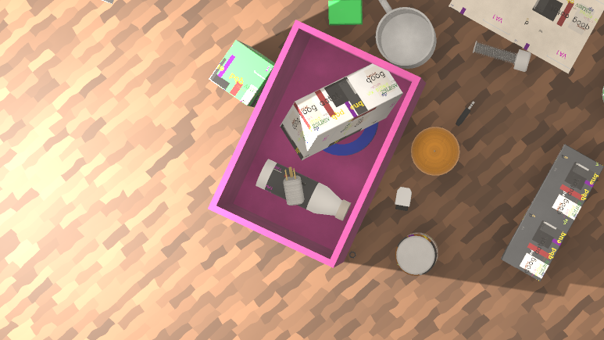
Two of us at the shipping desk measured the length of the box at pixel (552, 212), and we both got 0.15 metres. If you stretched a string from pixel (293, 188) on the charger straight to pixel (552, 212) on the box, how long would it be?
0.3 metres
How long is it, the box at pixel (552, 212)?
0.15 metres
